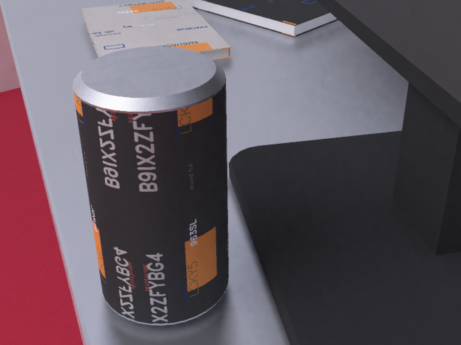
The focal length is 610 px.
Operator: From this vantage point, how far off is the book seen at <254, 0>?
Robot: 73.8cm.
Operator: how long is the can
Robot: 13.2cm.
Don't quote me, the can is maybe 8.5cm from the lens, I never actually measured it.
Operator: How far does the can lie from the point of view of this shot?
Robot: 25.4cm.
